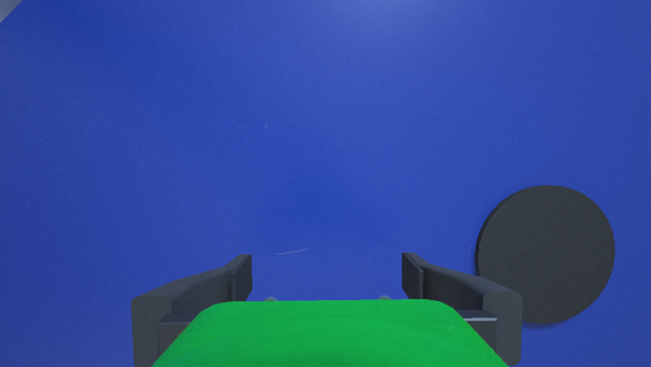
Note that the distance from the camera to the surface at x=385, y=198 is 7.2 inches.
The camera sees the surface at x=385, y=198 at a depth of 7.2 inches.
